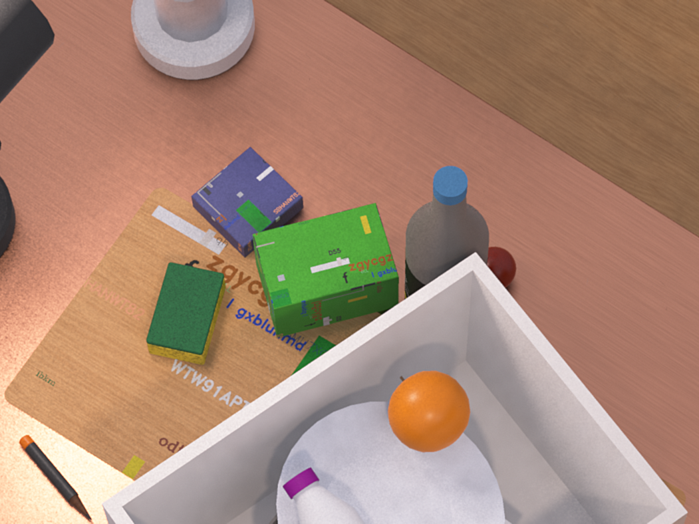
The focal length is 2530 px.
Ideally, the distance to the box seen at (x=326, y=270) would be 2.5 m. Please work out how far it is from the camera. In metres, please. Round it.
2.4 m
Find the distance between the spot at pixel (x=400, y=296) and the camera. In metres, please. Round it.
2.5 m
